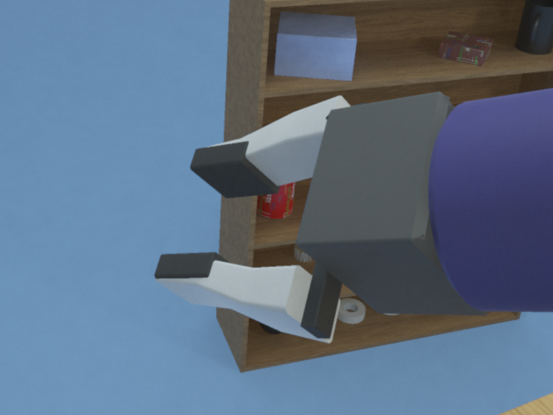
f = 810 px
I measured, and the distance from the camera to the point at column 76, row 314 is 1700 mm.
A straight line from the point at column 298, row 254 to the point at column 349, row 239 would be 1421 mm long.
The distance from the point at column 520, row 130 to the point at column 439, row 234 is 35 mm.
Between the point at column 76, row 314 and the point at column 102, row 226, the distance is 333 mm.
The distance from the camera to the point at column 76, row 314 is 1700 mm.
